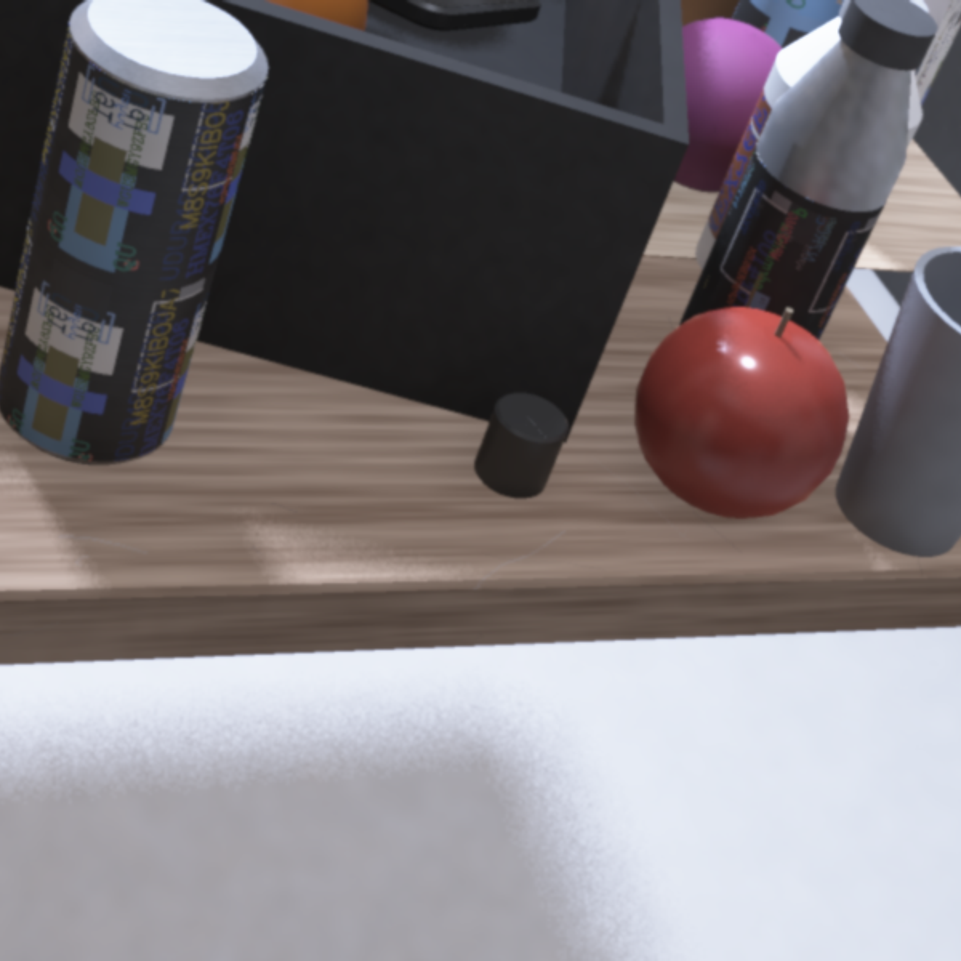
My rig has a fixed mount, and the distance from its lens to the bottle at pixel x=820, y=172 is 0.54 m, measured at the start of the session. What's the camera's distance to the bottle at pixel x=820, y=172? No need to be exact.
0.54 m

